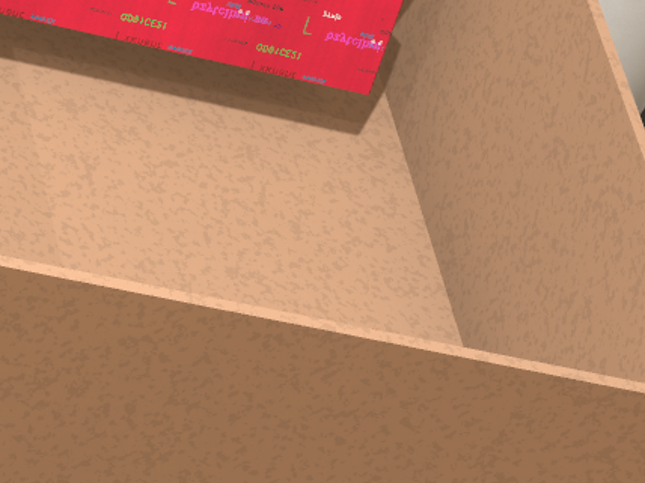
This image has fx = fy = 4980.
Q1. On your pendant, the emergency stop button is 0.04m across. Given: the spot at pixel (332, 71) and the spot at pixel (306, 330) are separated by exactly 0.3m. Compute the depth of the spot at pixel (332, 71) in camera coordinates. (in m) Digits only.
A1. 1.83

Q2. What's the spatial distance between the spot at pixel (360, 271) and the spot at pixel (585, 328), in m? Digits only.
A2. 0.12

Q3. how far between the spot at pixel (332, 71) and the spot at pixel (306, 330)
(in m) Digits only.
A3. 0.3

